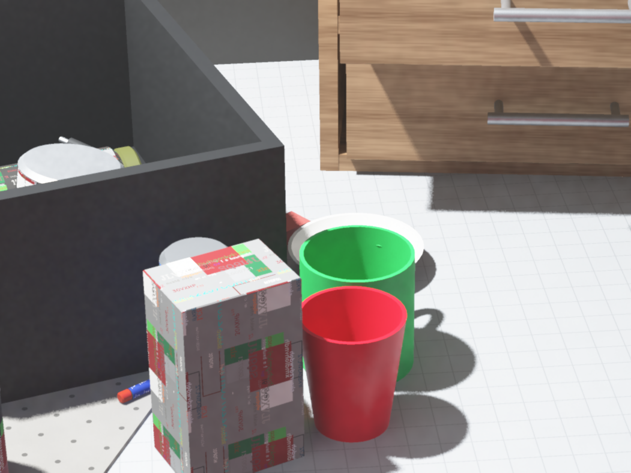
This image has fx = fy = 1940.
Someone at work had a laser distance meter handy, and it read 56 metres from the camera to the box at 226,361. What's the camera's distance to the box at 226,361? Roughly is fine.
About 1.3 metres, going by the photo. Is 56 metres a typo?
